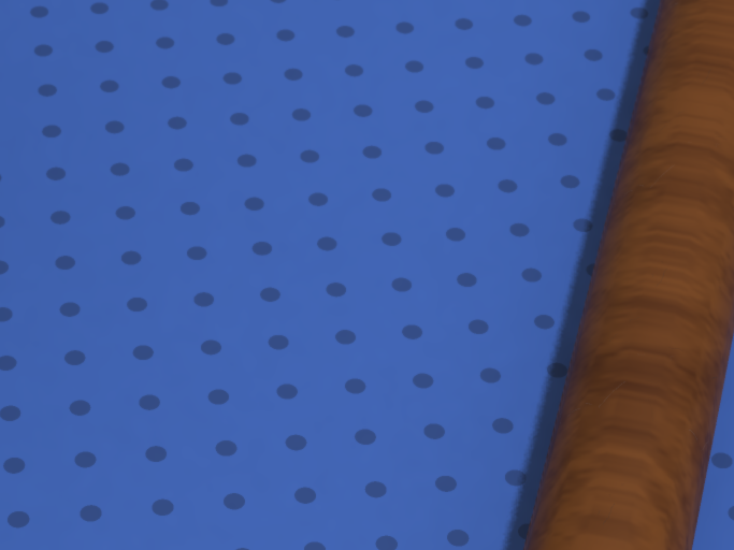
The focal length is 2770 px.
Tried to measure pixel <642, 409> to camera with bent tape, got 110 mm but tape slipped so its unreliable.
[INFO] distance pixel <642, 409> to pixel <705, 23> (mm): 96
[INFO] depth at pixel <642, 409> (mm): 427
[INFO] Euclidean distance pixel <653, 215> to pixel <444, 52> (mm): 81
